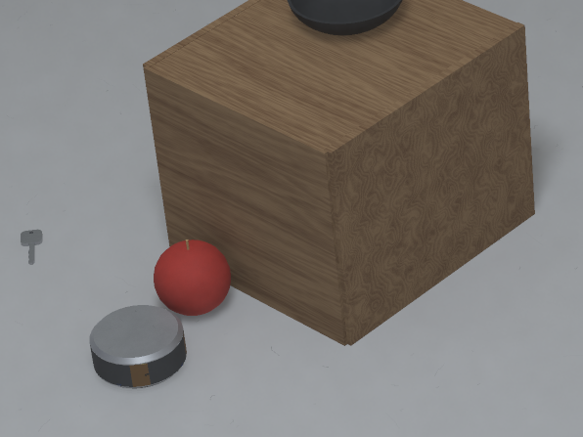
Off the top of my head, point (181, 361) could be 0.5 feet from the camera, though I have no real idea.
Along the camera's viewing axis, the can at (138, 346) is 8.2 feet out.
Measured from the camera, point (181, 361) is 8.3 feet away.
